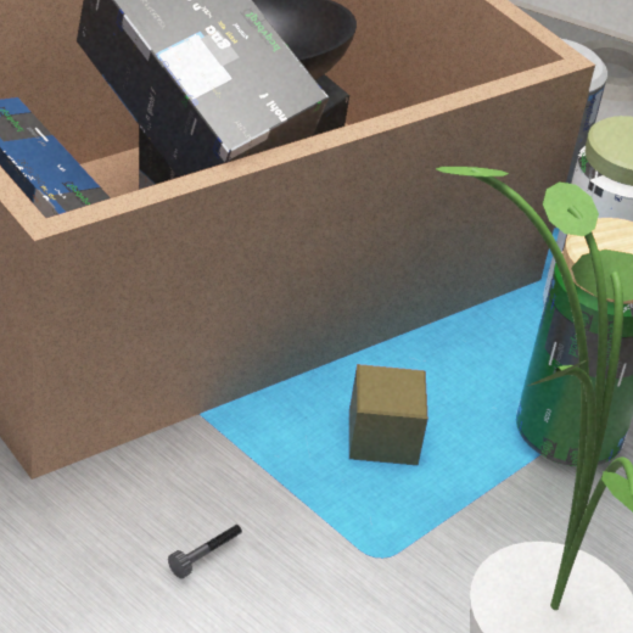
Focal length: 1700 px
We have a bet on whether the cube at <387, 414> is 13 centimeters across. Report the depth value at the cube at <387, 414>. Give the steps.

Physical span: about 4.5 cm
Opposite edges: (348, 411), (427, 418)
Span in the image = sqrt((427 - 348)^2 + (418 - 411)^2) = 79 px
Distance = focal length * physical span / span in the image = 1700 * 4.5 / 79 = 96.8 cm
